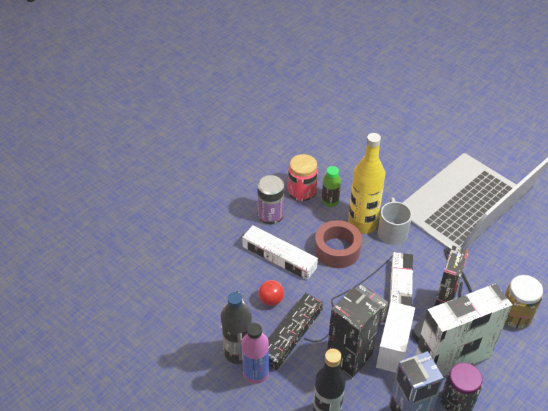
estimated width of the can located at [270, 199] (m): 0.06
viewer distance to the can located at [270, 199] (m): 1.89
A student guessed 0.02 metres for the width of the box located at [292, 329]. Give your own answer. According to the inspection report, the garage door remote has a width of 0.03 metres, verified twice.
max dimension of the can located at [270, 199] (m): 0.13
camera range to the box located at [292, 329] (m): 1.71
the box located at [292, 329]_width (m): 0.05
